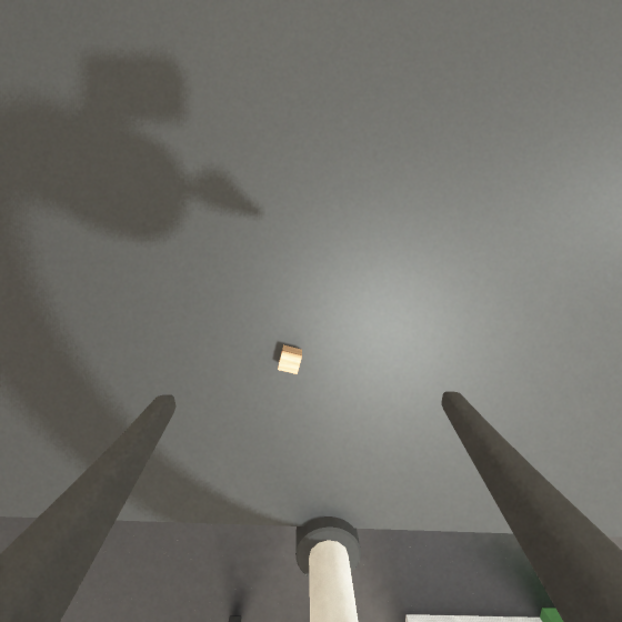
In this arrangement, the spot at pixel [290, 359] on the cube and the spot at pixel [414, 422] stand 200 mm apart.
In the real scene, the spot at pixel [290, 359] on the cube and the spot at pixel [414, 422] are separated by 200 mm, point to point.
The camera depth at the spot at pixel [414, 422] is 431 mm.
